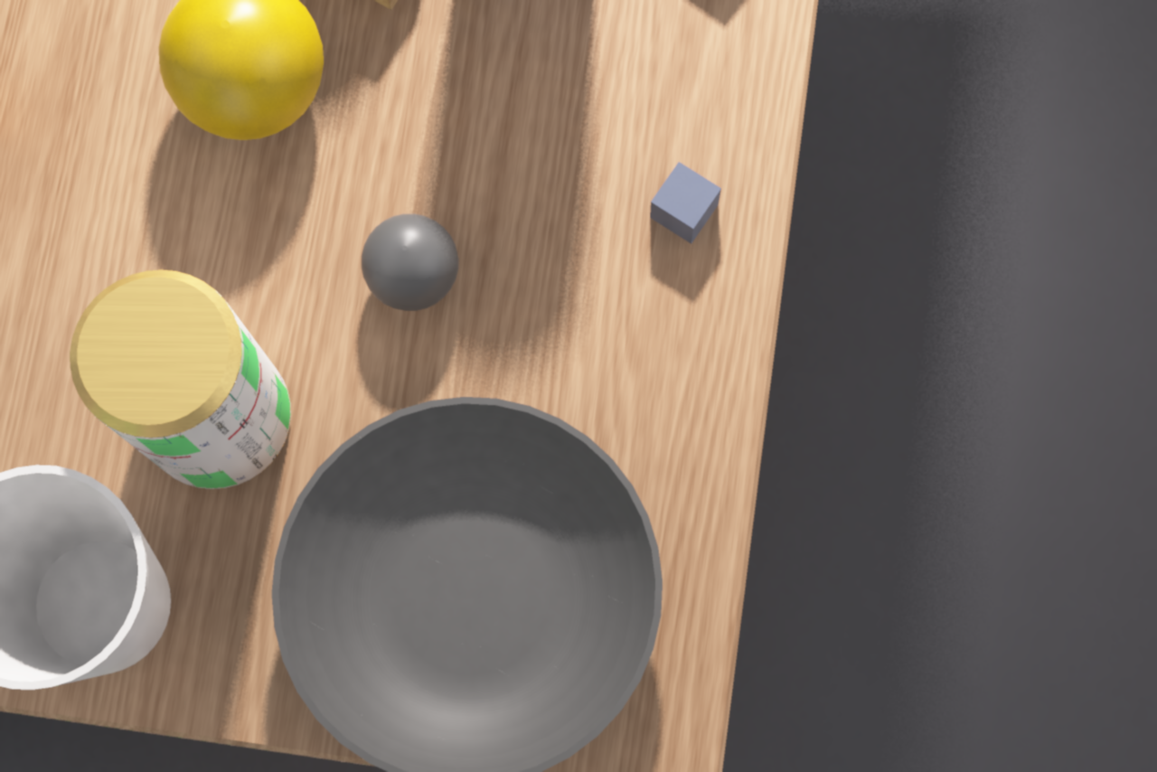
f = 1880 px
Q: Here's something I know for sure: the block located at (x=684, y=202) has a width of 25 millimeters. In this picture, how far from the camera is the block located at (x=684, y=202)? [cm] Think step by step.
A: Actual span = 2.5 cm (from the question)
Endpoints: (661, 187), (708, 218)
Span in pixels = sqrt((708 - 661)^2 + (218 - 187)^2) = 56 px
Distance = focal length * actual span / span in pixels = 1880 * 2.5 / 56 = 83.9 cm
